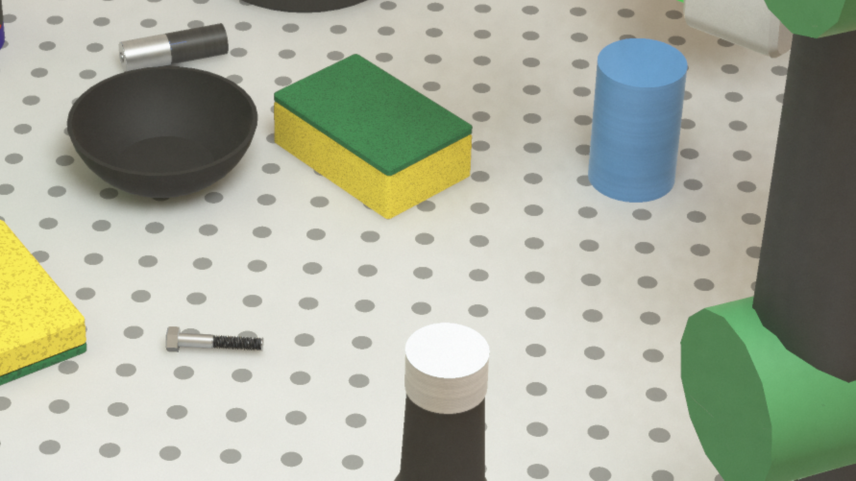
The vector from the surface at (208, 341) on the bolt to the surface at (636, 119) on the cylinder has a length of 0.29 m.
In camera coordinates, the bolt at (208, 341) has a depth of 1.28 m.
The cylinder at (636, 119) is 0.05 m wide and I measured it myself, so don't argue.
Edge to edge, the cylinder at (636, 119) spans 0.05 m.
